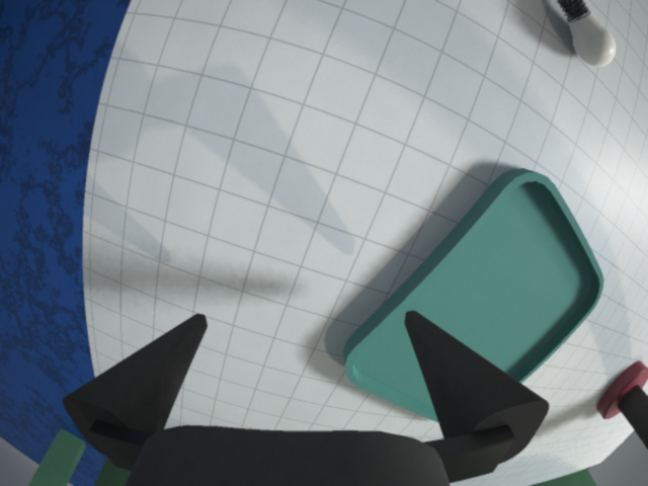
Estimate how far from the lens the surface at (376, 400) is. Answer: 7.9 in
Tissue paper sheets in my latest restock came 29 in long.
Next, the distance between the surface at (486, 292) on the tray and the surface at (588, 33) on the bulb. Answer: 6.4 in
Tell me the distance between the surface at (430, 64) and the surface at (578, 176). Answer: 4.6 in
